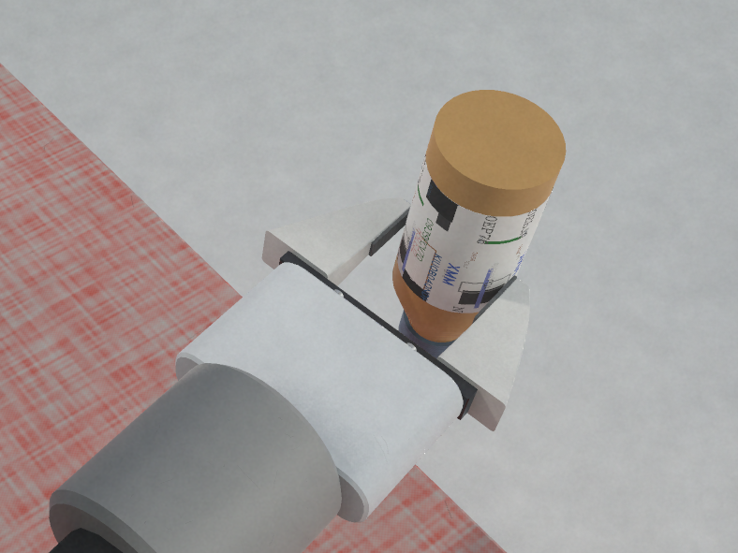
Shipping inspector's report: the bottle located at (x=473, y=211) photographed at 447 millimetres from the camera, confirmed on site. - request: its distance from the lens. The depth is 447 millimetres.
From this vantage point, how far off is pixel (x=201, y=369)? The depth is 419 millimetres.
